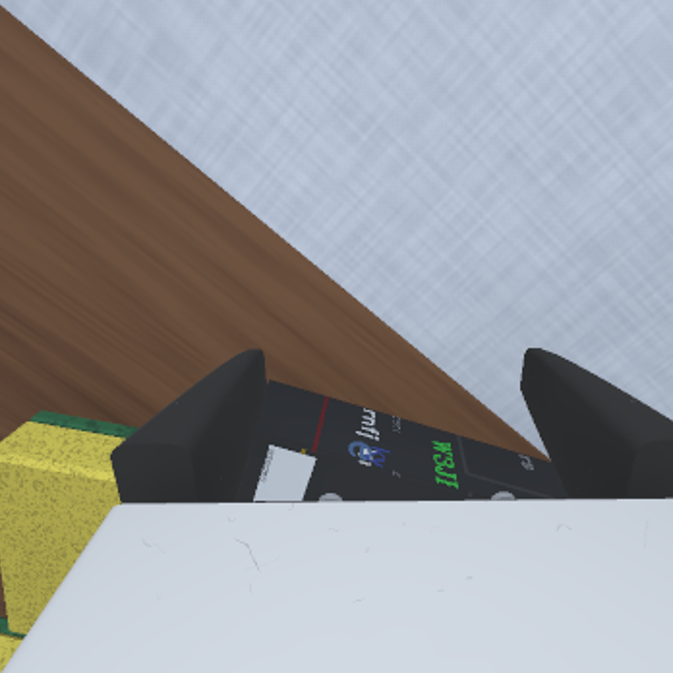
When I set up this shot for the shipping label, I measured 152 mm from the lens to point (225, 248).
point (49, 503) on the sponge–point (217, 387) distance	109 mm
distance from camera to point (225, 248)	152 mm
